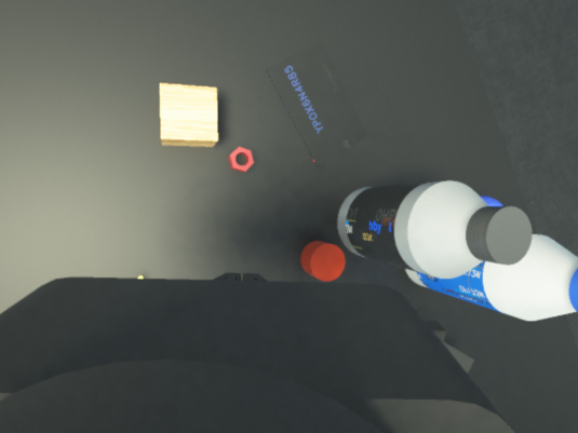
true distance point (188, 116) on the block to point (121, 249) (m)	0.105
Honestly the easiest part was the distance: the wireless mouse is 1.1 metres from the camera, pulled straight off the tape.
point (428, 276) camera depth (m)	0.299
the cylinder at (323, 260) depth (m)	0.277
